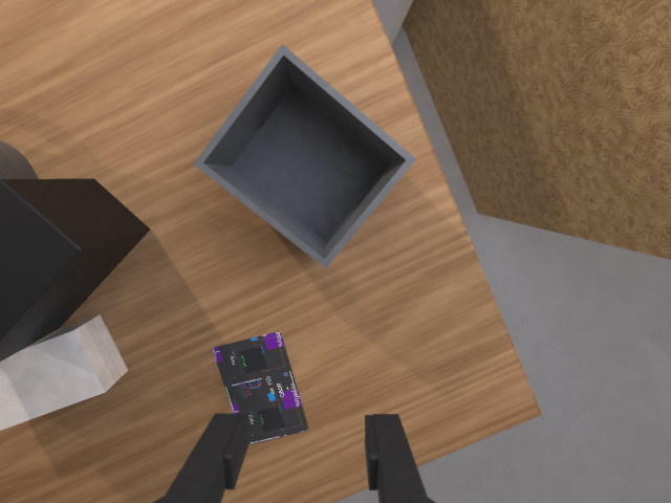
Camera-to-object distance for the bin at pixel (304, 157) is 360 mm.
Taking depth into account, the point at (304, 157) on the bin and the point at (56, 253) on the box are 201 mm apart.
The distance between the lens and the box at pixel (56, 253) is 267 mm.
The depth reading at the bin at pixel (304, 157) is 360 mm.
